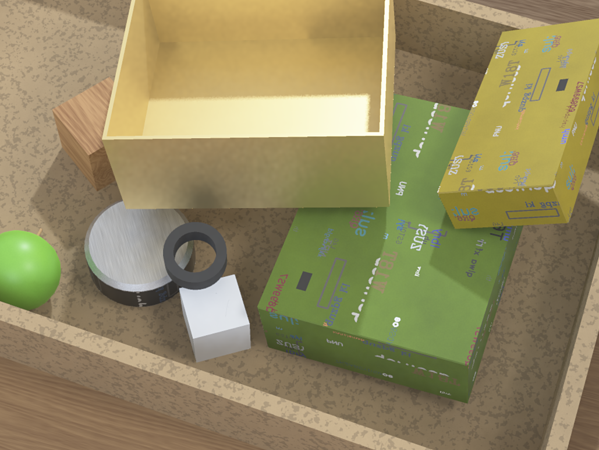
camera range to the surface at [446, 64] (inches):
44.6
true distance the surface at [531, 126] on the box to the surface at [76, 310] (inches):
14.9
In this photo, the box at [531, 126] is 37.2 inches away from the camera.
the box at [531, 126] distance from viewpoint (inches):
37.2
